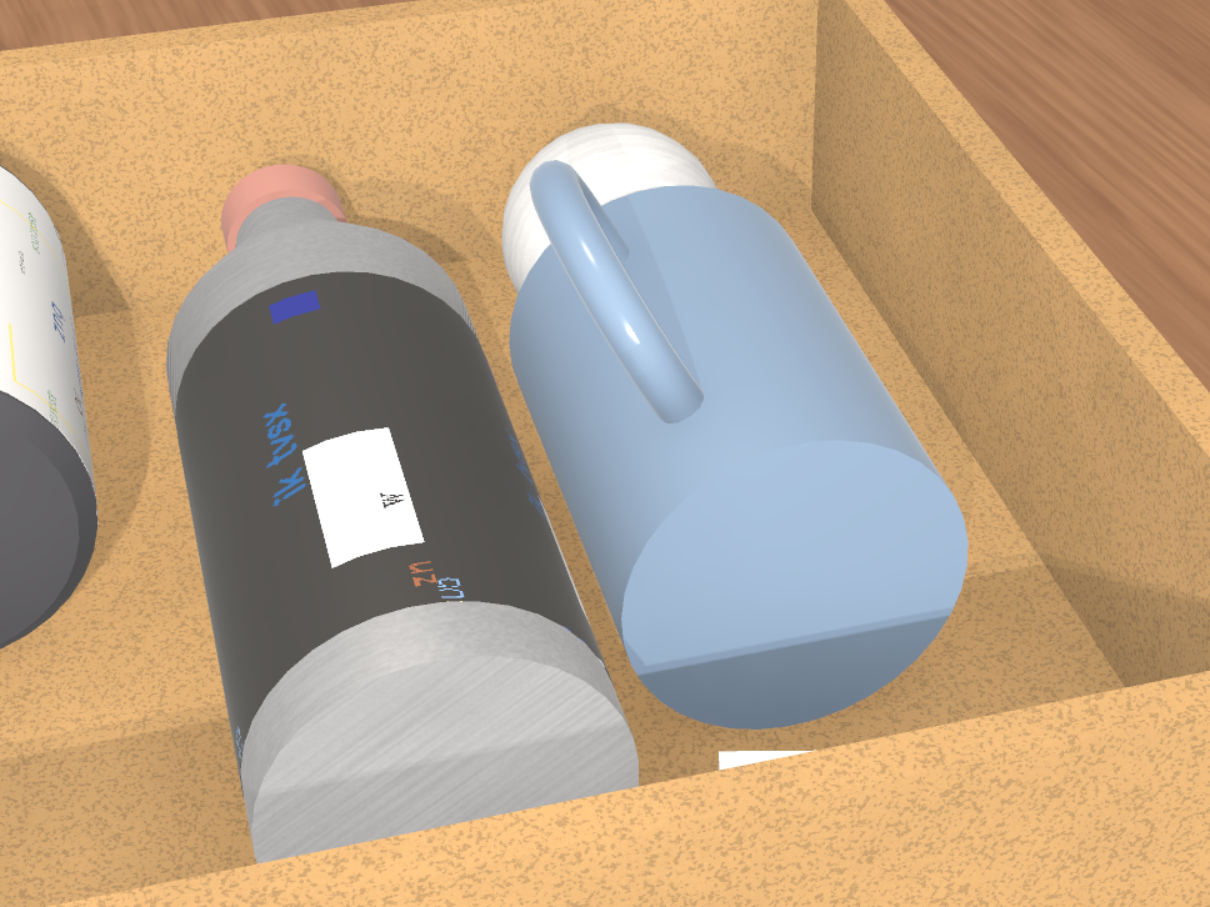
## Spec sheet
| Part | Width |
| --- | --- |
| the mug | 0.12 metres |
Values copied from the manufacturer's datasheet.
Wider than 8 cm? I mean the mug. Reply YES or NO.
YES.
